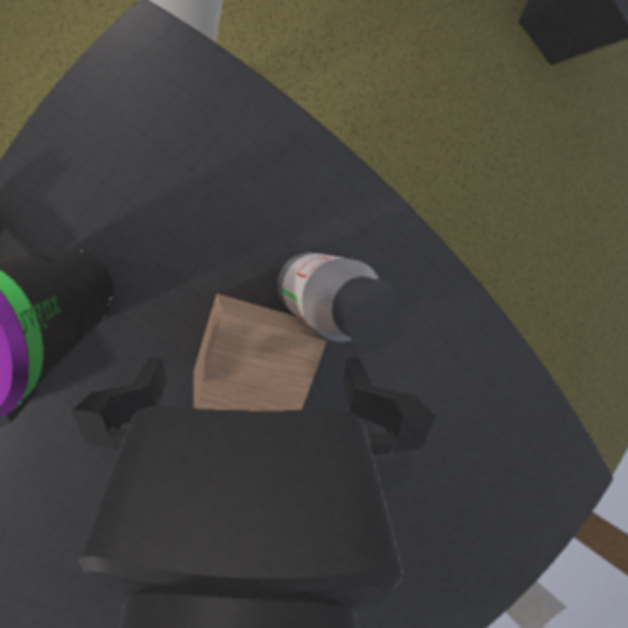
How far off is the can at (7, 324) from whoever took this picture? About 7.4 centimeters from the camera.
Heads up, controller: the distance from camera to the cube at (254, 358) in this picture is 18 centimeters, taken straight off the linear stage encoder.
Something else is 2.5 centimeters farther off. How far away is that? It works out to 20.5 centimeters.
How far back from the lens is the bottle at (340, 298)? That's 15.7 centimeters.
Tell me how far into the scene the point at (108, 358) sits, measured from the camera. 20.8 centimeters from the camera.
